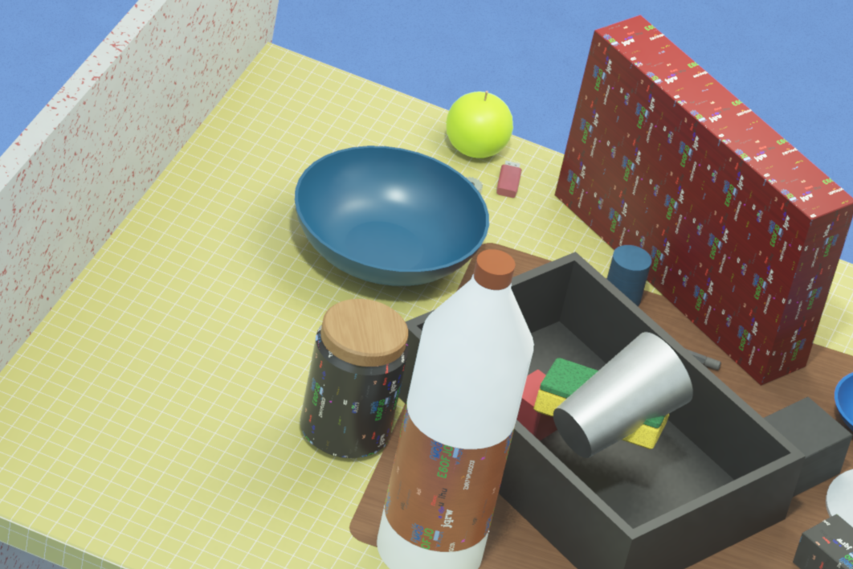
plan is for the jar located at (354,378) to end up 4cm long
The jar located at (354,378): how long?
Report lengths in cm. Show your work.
Distance from the camera: about 289.2 cm
Endpoints: (339, 457), (370, 300)
Apparent size = sqrt((370 - 339)^2 + (457 - 300)^2) = 160 px
Focal length: about 3450 px
Physical size = distance from the camera * apparent size / focal length = 289.2 * 160 / 3450 = 13.4 cm
